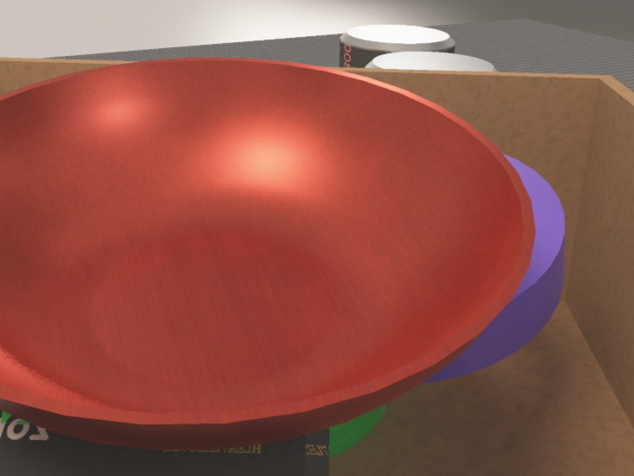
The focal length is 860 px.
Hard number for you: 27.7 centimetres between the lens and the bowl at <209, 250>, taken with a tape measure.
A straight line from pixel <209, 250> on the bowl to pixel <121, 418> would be 11.8 centimetres long.
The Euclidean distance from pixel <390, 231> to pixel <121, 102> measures 10.3 centimetres.
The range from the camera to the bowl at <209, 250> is 27.7 centimetres.
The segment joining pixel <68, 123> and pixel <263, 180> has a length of 6.7 centimetres.
